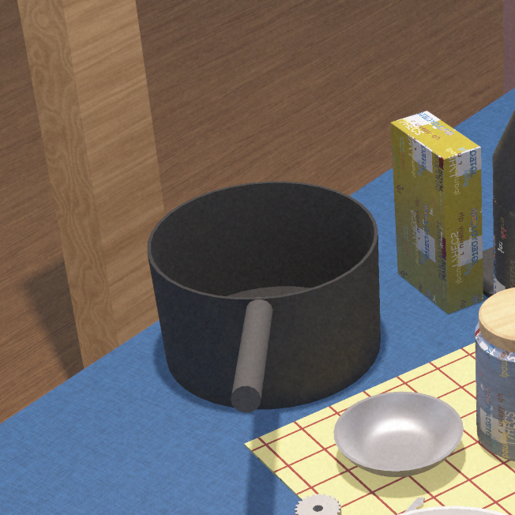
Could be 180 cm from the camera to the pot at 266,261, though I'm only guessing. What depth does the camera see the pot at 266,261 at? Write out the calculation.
Real size ≈ 19.1 cm
Opposite edges: (158, 313), (378, 277)
Size in the image = √((378 − 158)² + (313 − 277)²) = 223 px
Focal length ≈ 1640 px
Depth = focal length × real size ÷ size in the image = 1640 × 19.1 ÷ 223 = 140.5 cm
